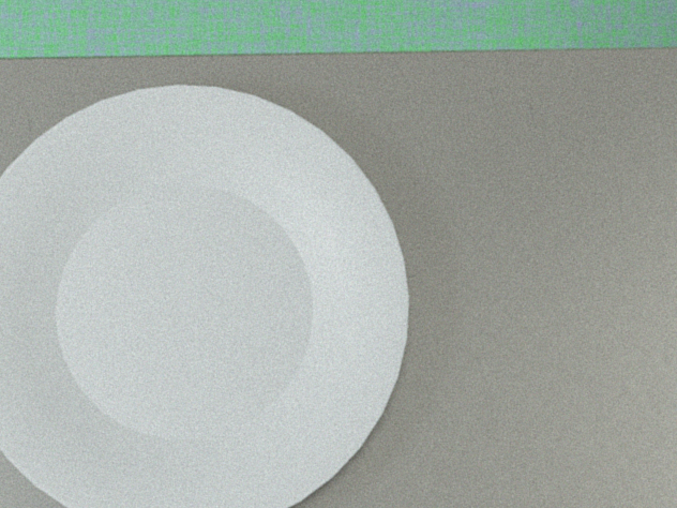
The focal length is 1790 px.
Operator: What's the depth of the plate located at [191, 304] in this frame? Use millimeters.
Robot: ~1040 millimetres
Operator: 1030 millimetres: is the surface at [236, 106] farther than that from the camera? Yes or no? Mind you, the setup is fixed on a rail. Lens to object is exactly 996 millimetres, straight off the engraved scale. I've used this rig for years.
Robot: No
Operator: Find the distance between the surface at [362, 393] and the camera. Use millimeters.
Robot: ~971 millimetres
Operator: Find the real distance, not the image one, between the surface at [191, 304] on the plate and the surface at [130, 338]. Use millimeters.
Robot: ~38 millimetres
